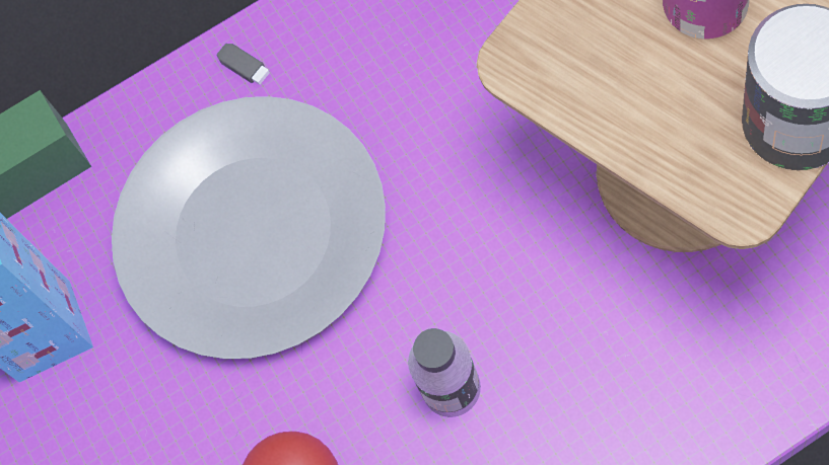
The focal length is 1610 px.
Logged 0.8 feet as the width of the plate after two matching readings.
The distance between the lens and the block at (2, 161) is 4.7 feet.
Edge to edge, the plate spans 0.8 feet.
